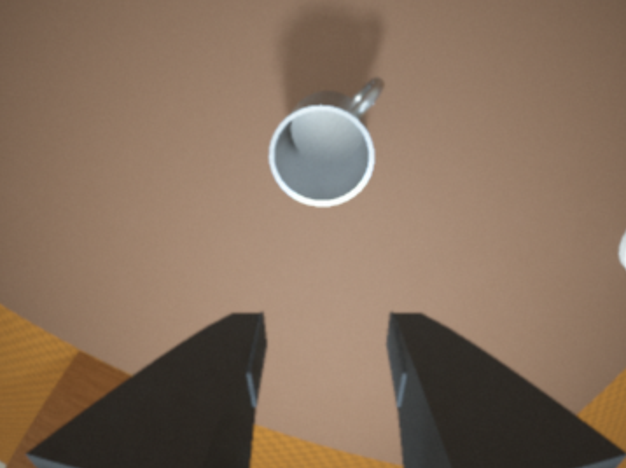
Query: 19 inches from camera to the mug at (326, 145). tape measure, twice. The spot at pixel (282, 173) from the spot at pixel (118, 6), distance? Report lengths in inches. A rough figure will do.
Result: 13 inches
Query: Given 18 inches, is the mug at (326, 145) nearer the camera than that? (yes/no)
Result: No.
